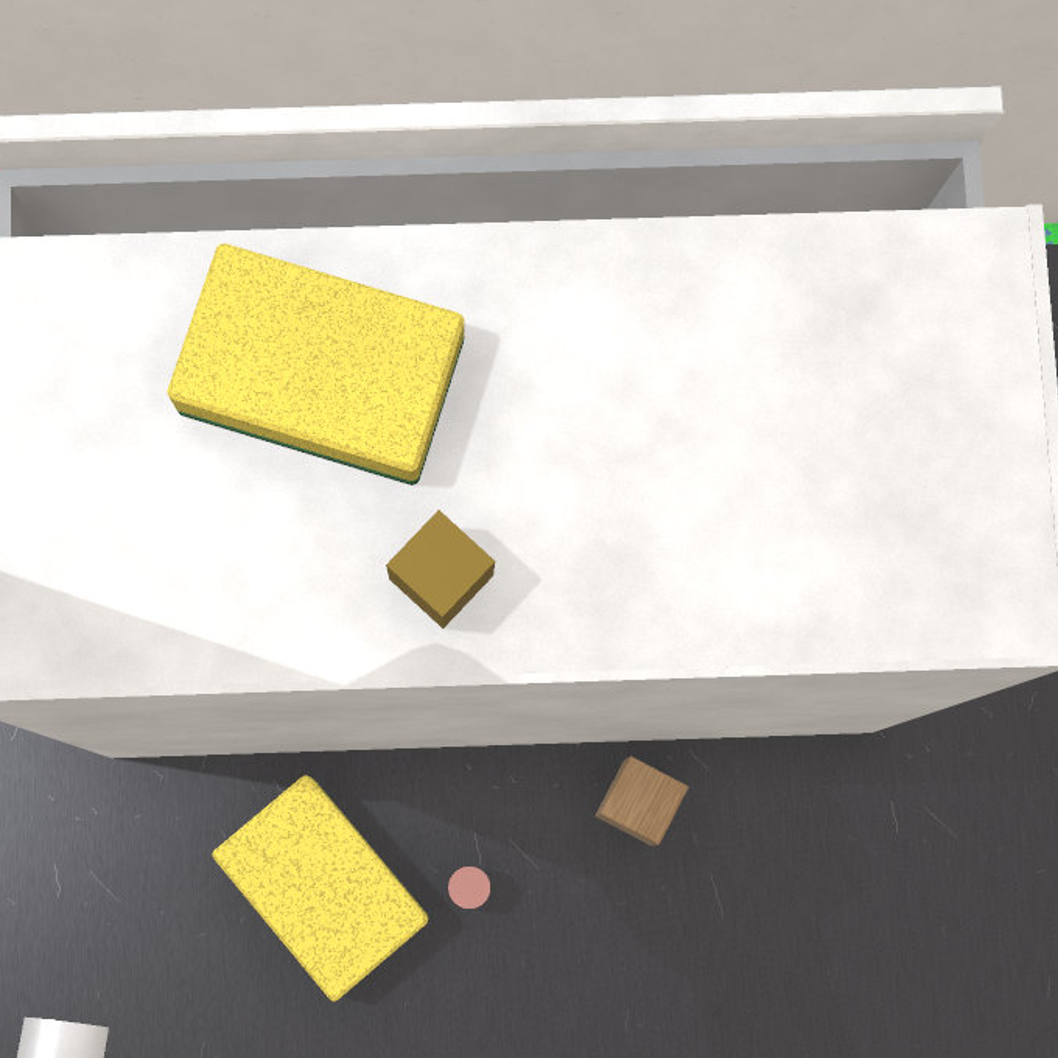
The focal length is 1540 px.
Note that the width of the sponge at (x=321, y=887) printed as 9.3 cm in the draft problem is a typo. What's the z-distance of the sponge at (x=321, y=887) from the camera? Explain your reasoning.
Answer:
Physical size ~ 7.2 cm
Opposite edges: (272, 928), (370, 846)
Size in pixels = sqrt((370 - 272)**2 + (928 - 846)**2) = 128 px
Depth = focal length * physical size / size in pixels = 1540 * 7.2 / 128 = 86.6 cm
